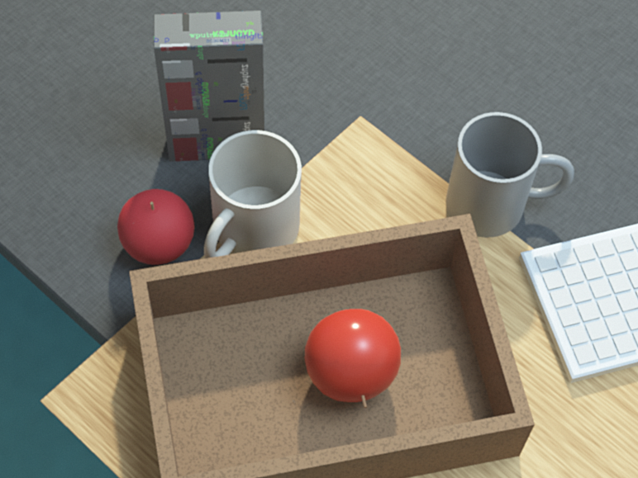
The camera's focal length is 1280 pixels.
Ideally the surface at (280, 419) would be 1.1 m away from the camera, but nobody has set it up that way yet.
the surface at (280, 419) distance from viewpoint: 1.101 m.
